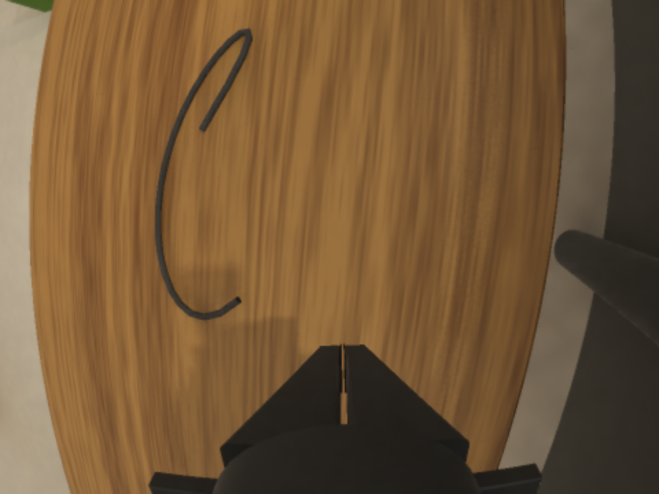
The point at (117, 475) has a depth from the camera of 396 mm.
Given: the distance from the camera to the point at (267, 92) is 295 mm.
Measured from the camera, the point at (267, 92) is 295 mm away.
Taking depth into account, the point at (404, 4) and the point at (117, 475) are 571 mm apart.
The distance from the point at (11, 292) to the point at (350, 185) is 2070 mm.
